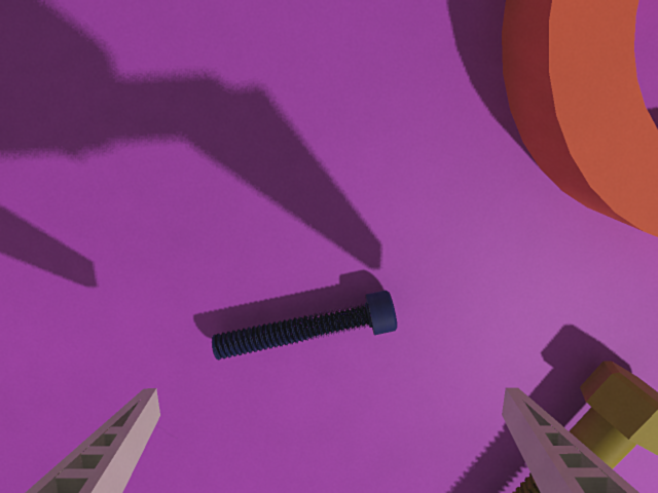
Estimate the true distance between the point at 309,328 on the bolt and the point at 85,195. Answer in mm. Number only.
72
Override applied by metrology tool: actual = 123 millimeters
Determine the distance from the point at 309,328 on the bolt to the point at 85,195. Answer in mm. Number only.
123
